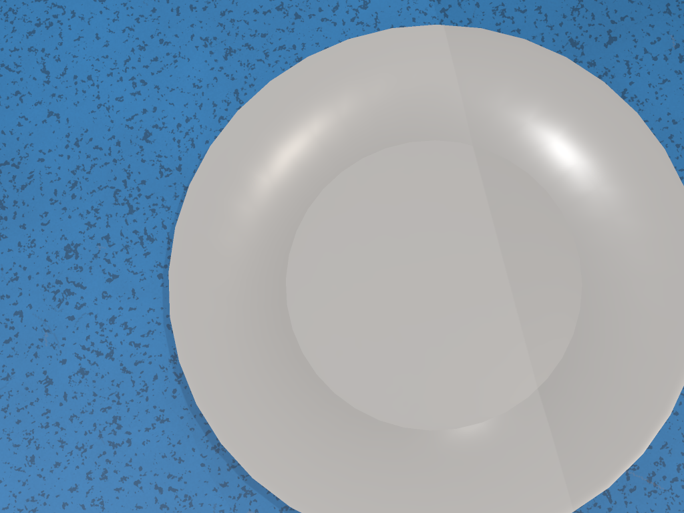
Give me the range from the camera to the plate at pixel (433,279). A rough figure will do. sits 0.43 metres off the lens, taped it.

0.43 metres.

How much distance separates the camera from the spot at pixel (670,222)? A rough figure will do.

Around 0.42 metres.

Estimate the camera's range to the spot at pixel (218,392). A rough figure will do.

Around 0.42 metres.

